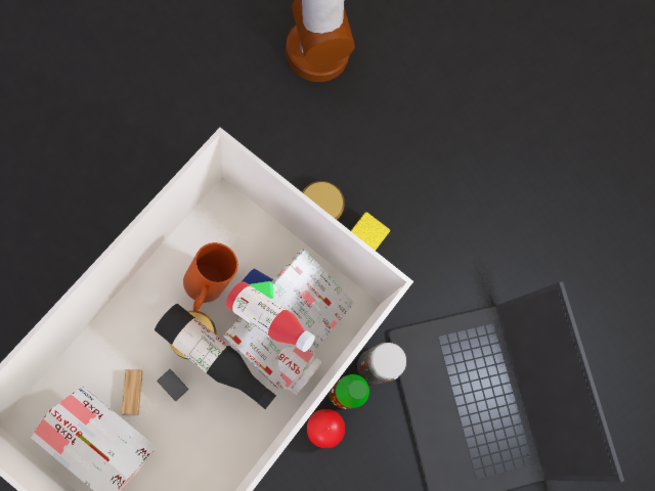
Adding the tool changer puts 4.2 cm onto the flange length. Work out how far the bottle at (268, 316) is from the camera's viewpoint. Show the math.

Physical size ≈ 15.6 cm
Opposite edges: (231, 292), (310, 344)
Size in pixels = √((310 − 231)² + (344 − 292)²) = 95 px
Focal length ≈ 730 px
Distance = focal length × physical size ÷ size in pixels = 730 × 15.6 ÷ 95 = 119.9 cm
